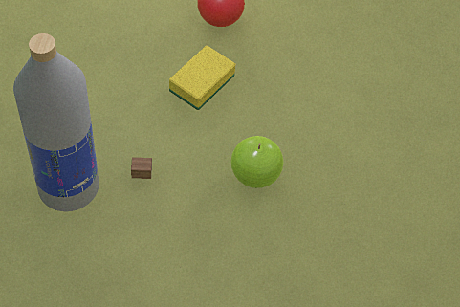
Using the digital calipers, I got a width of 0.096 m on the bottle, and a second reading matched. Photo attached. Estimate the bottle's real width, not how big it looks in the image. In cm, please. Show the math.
True size ≈ 9.6 cm (given)
No estimate is needed, so the answer is 9.6 cm.
